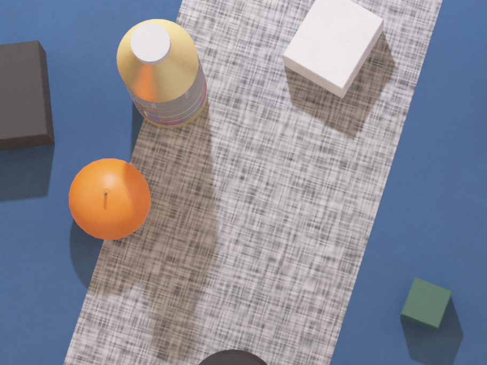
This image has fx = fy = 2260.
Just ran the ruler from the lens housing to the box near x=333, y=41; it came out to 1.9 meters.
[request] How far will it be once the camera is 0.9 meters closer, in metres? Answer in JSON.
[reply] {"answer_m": 1}
